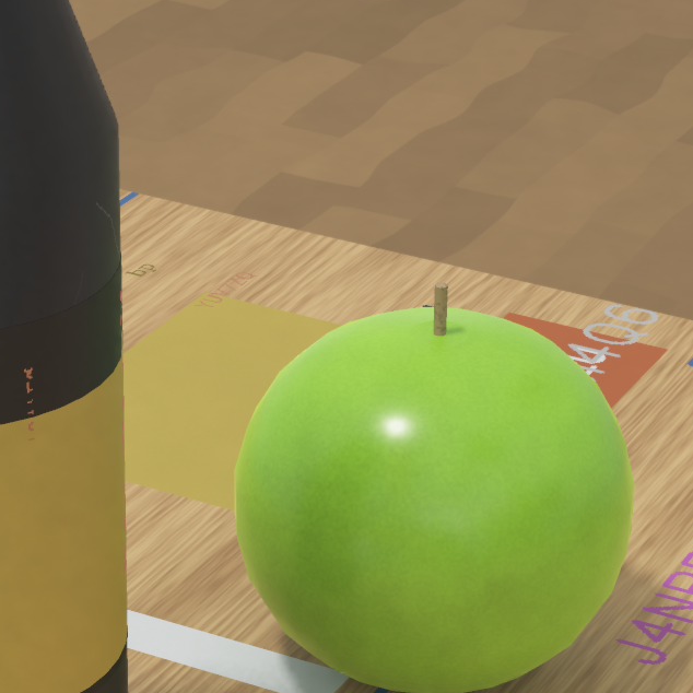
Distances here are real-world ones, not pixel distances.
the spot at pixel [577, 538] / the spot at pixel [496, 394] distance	3.1 cm
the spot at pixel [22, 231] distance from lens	48.2 cm
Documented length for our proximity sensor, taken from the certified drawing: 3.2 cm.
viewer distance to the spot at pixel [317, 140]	246.7 cm
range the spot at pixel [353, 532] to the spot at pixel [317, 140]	191.1 cm
